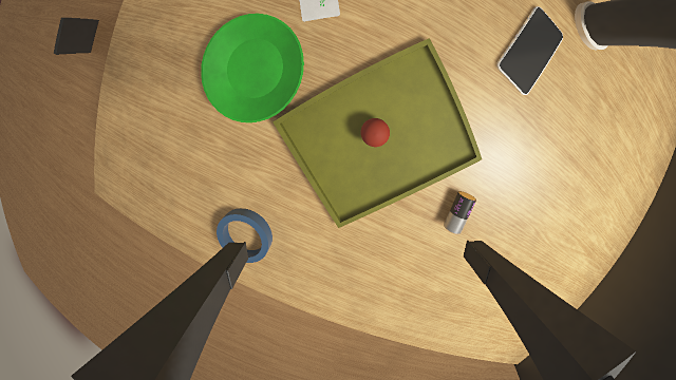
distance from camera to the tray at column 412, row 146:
377 mm
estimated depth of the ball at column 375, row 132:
335 mm
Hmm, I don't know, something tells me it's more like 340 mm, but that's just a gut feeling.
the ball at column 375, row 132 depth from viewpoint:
335 mm
